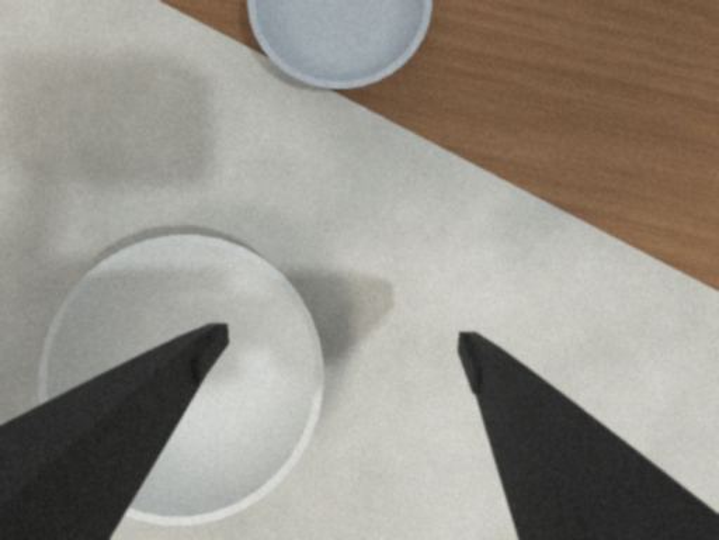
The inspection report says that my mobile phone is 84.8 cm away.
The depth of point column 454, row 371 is 18.9 cm.
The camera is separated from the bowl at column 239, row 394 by 18.5 cm.
